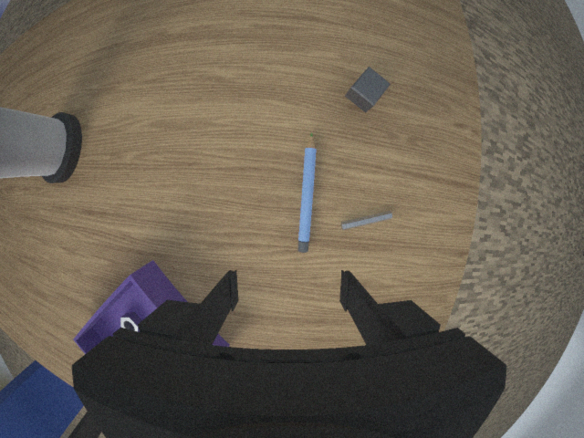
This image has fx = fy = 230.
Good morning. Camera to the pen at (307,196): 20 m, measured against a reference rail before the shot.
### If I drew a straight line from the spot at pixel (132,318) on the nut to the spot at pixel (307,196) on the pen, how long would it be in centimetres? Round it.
About 24 cm.

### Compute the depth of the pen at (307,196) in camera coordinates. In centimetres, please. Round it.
It looks closer to 20 cm, so I'd double-check that 20 m.

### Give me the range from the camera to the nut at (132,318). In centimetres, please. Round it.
About 21 cm.

